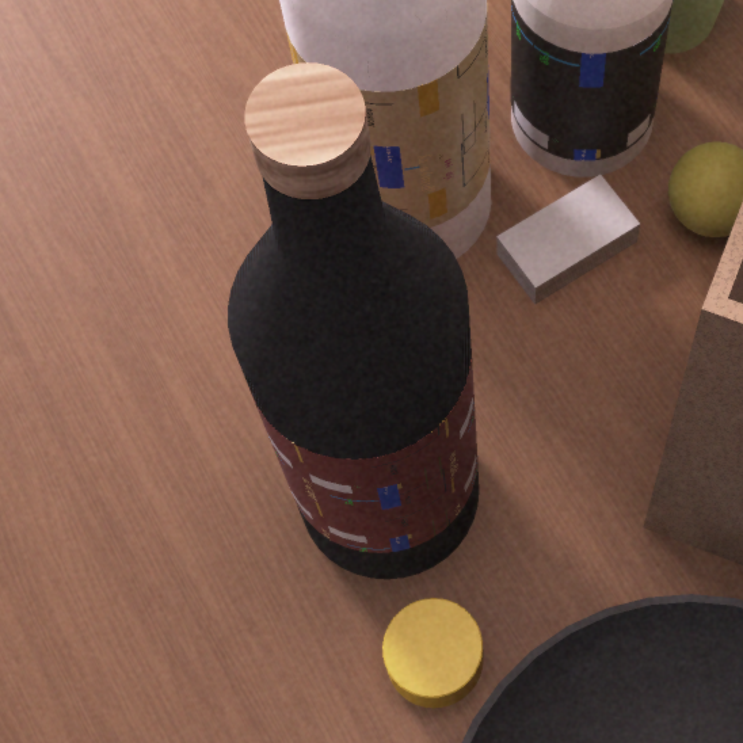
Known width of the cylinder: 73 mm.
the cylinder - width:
73 mm
